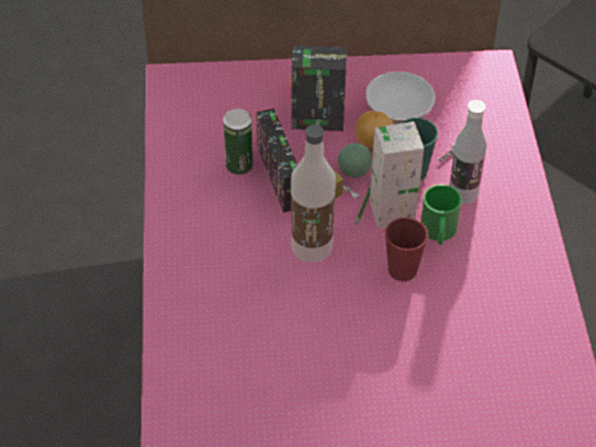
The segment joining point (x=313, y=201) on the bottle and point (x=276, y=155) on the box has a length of 0.2 m.
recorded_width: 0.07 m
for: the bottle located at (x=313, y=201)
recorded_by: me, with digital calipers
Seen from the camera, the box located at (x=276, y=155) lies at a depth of 2.31 m.
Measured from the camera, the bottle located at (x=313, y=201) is 2.14 m away.
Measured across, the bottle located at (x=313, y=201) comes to 0.07 m.
